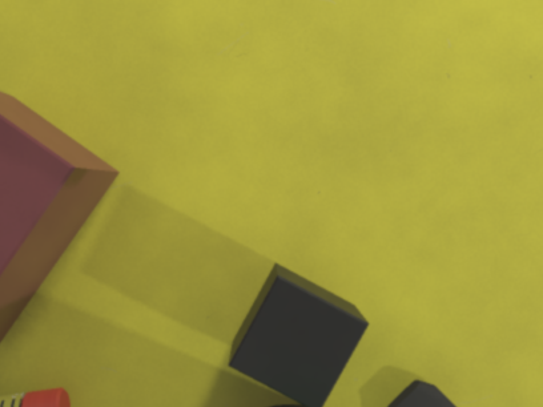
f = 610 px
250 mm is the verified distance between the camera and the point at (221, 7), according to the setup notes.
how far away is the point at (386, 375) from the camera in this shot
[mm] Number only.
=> 255
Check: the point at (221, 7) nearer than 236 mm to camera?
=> no
